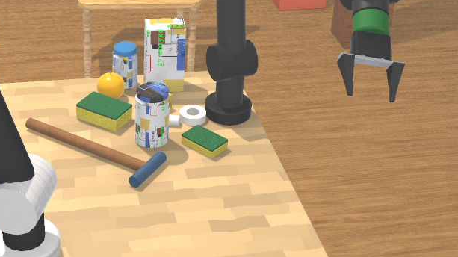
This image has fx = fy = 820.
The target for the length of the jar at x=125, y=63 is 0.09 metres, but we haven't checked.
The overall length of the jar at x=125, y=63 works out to 0.12 metres.
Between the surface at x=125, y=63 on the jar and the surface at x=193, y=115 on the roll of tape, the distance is 0.22 metres.
